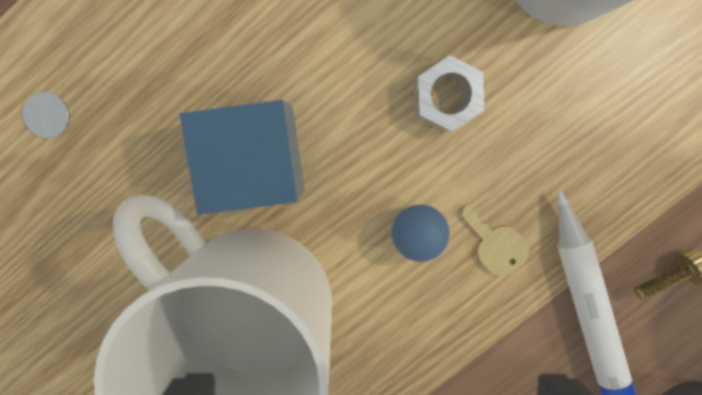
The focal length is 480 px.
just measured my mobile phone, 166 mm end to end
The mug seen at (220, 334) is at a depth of 266 mm.
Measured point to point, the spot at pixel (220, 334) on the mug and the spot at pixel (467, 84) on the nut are 189 mm apart.
